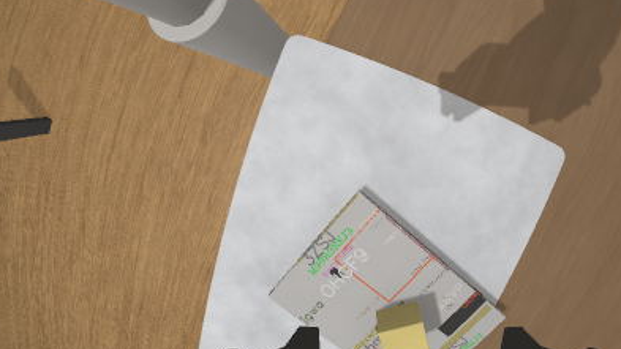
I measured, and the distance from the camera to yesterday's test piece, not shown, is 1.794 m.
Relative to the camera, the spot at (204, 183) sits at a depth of 1.346 m.
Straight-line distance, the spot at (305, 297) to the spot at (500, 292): 0.208 m.
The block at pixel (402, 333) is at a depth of 0.31 m.
